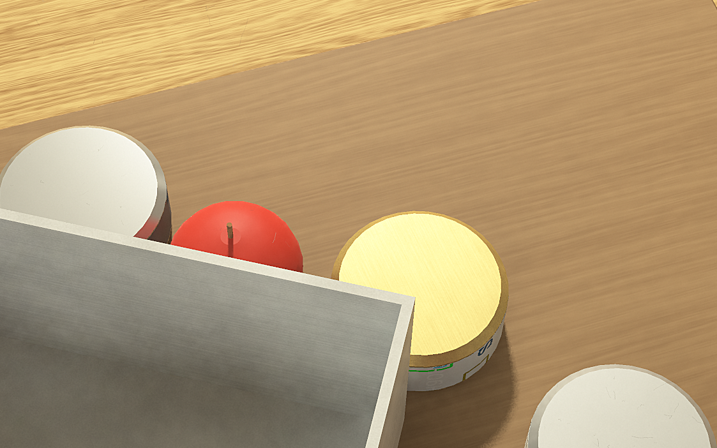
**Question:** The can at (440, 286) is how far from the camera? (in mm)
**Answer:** 692

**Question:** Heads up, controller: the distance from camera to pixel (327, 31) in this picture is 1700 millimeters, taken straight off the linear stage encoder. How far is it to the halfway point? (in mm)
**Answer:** 850

